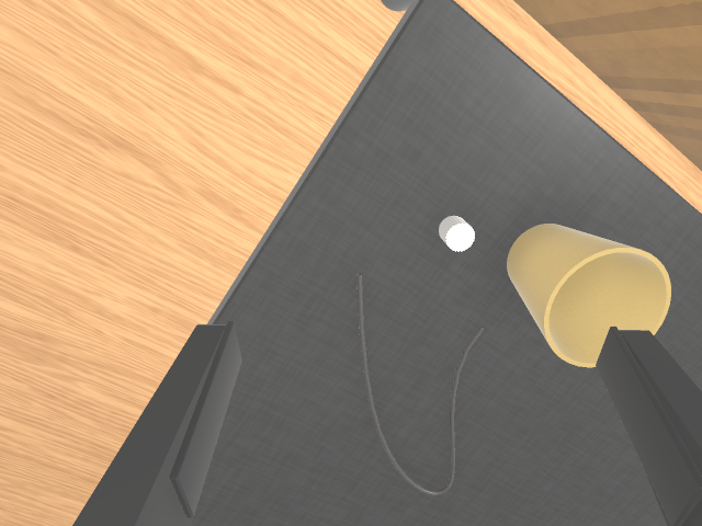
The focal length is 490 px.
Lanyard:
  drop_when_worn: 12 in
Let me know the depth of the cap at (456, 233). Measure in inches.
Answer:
12.9 in
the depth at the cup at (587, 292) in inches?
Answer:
13.6 in
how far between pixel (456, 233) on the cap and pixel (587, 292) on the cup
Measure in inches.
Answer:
4.2 in
